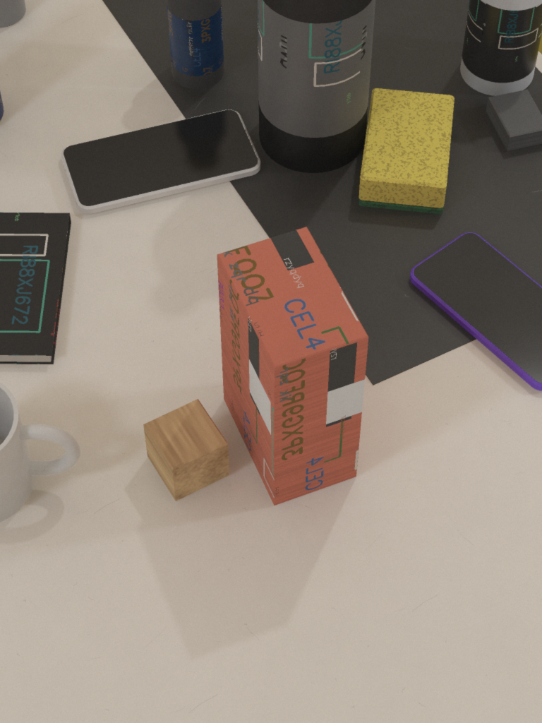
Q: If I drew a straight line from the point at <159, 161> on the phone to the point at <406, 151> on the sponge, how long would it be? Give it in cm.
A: 19.8 centimetres
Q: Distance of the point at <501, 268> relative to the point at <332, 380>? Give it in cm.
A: 26.1 centimetres
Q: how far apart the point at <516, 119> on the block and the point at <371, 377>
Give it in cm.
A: 27.7 centimetres
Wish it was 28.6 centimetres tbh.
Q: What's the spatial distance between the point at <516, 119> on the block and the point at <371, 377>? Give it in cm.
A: 27.7 centimetres
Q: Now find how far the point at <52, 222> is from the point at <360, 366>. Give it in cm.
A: 34.1 centimetres
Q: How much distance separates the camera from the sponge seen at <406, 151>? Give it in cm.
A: 114.2 centimetres
